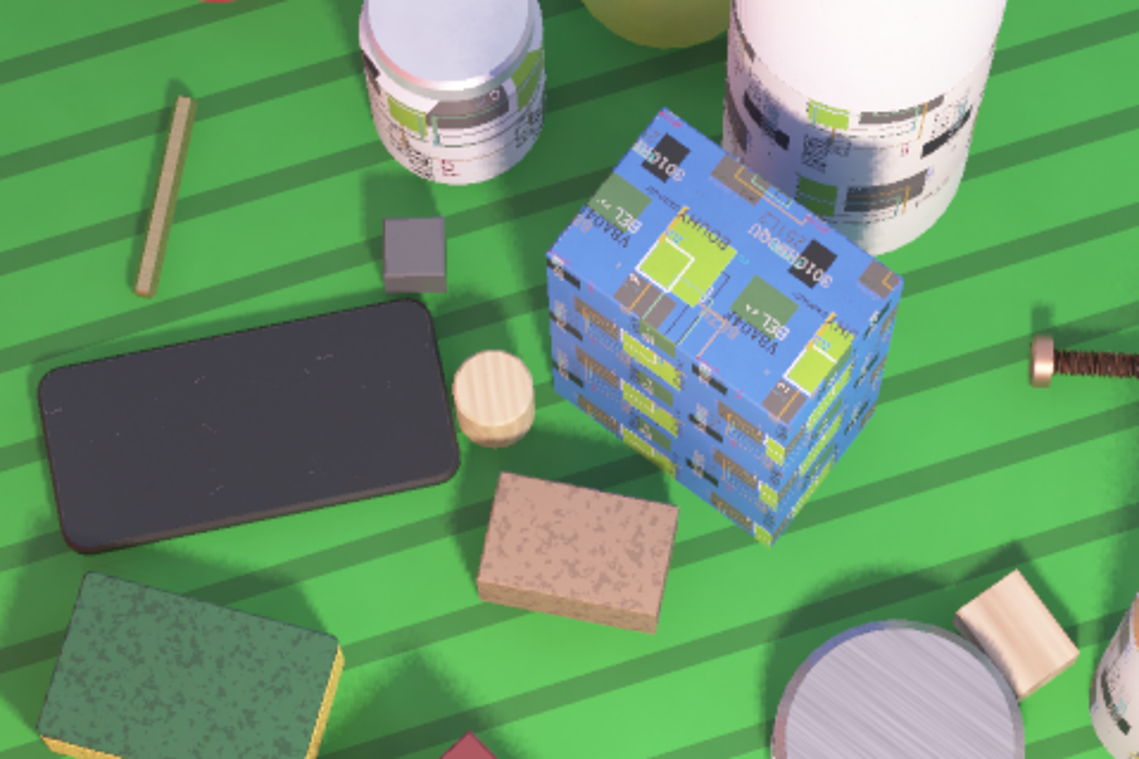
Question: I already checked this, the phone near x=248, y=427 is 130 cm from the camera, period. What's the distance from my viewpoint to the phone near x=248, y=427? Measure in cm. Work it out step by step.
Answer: Depth ≈ 130.0 cm (given)
So the depth is 130.0 cm.
